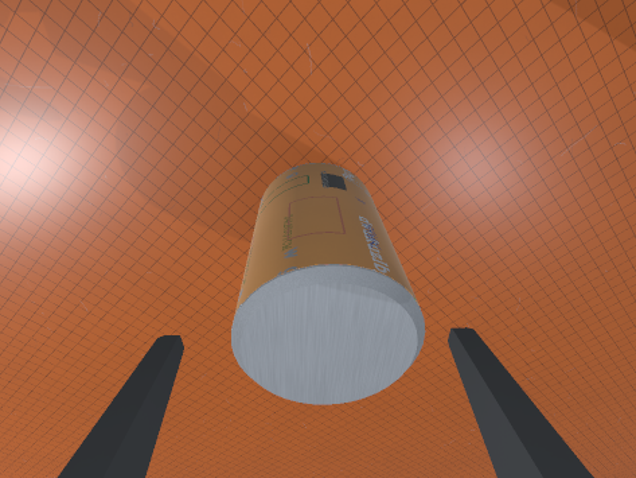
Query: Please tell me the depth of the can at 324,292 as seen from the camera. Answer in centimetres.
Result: 11 centimeters
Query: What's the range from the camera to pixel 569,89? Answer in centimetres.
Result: 19 centimeters
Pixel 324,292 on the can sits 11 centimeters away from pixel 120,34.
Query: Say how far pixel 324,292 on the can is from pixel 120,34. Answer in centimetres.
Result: 11 centimeters
